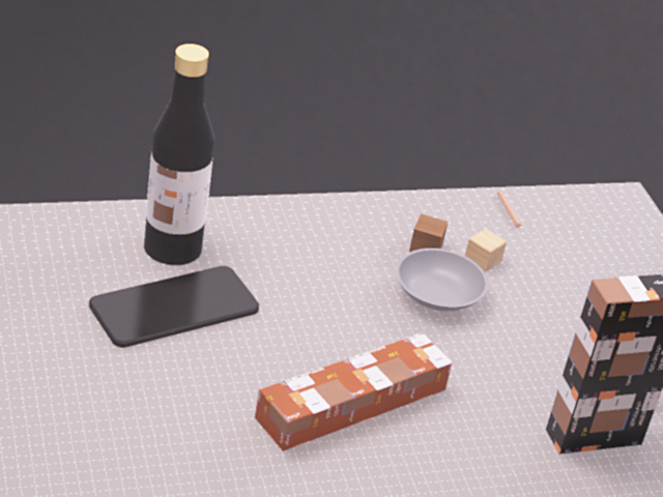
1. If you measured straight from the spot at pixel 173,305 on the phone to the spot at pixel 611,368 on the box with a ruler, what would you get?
Approximately 1.4 feet.
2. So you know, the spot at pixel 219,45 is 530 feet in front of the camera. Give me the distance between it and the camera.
530 feet can't be right. It looks like about 11.2 feet.
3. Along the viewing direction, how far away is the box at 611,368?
It's roughly 4.5 feet from the lens.
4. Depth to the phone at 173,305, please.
The phone at 173,305 sits about 4.9 feet away.
